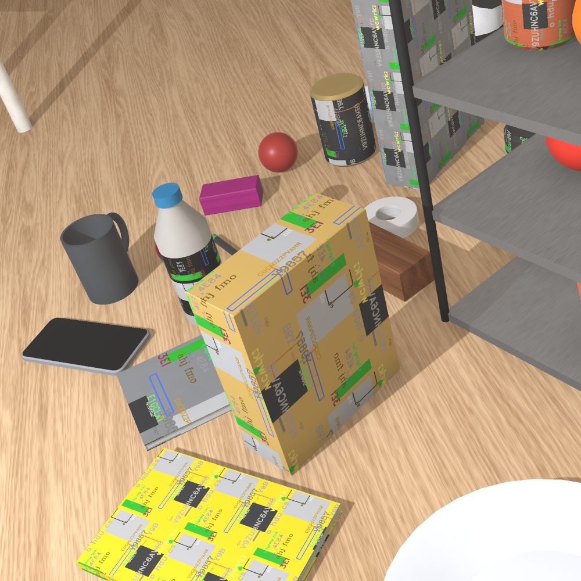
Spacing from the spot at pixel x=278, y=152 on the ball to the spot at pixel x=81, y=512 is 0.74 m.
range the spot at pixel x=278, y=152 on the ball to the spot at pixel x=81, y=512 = 0.74 m
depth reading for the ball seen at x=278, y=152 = 1.51 m
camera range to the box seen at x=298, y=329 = 0.92 m
